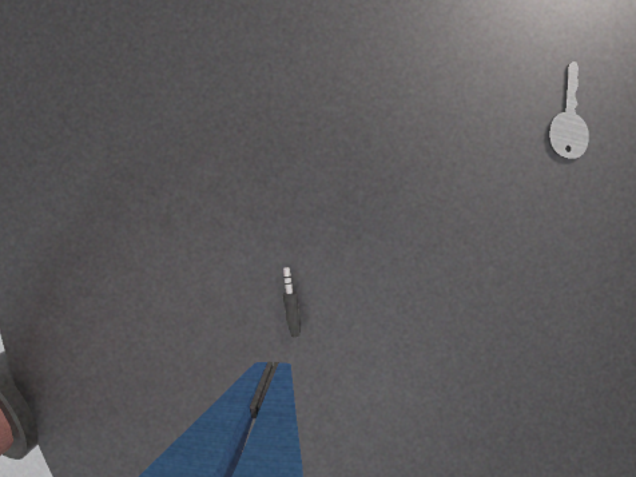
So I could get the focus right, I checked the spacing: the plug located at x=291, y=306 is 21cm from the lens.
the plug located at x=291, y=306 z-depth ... 21cm
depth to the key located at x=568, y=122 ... 18.2cm
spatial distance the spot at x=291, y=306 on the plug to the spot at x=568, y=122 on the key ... 18.2cm
